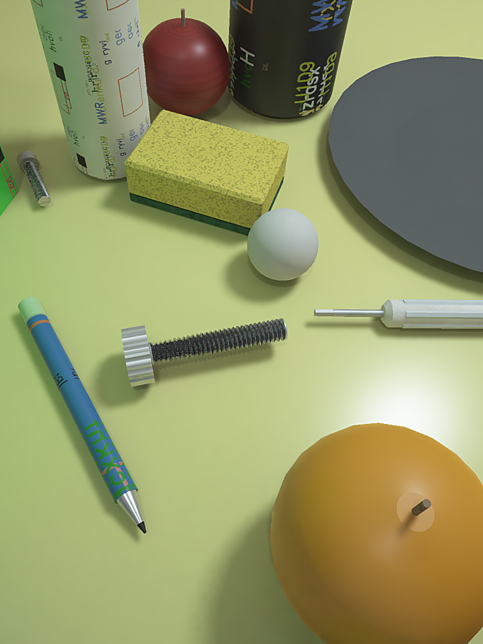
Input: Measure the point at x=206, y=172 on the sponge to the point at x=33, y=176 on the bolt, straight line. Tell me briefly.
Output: Looks like 11 cm.
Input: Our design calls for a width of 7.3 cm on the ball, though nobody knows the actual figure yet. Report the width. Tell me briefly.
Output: It's about 3.8 cm across.
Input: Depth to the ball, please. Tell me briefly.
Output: Approximately 27.6 cm.
